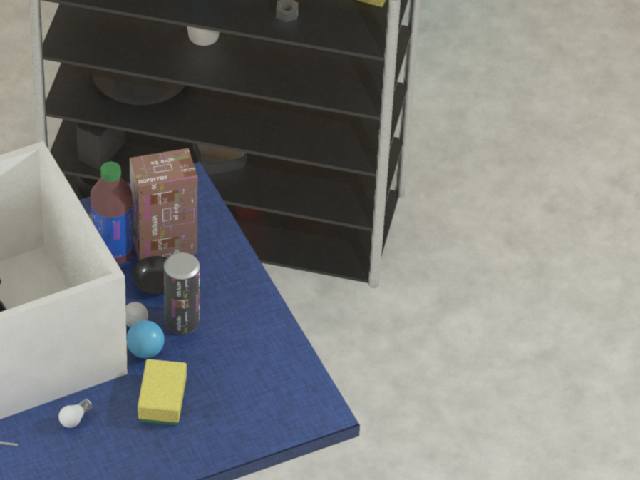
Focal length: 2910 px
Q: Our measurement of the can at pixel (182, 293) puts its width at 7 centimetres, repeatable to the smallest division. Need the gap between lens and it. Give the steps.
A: True size ≈ 7.0 cm (as stated)
Edge pixels: (164, 293), (199, 293)
Size in the image = 199 - 164 = 35 px
Distance from the camera = focal length × true size / size in the image = 2910 × 7.0 / 35 = 582.0 cm
